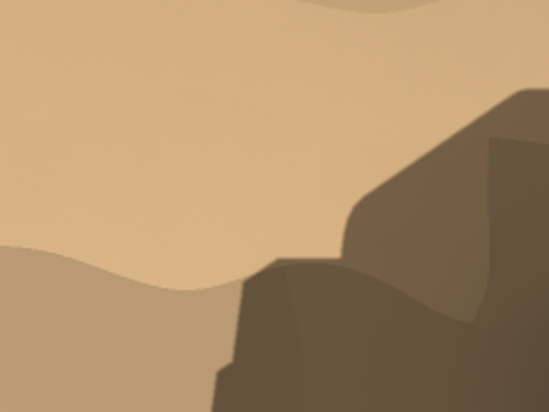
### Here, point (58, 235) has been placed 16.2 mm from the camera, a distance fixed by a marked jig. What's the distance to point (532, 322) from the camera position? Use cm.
15.5 cm

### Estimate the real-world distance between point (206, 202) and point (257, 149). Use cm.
1.1 cm

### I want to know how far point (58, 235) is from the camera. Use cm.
16.2 mm can't be right. It looks like about 16.2 cm.

